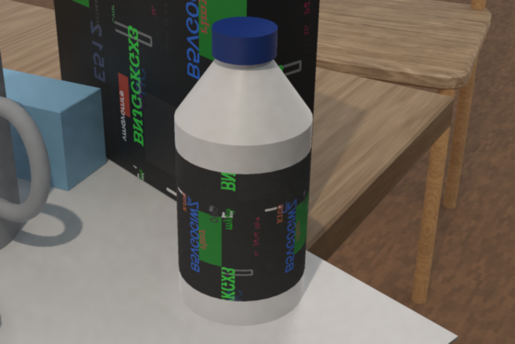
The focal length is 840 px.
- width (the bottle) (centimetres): 6.4
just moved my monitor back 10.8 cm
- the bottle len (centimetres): 15.1
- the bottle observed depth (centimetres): 38.3
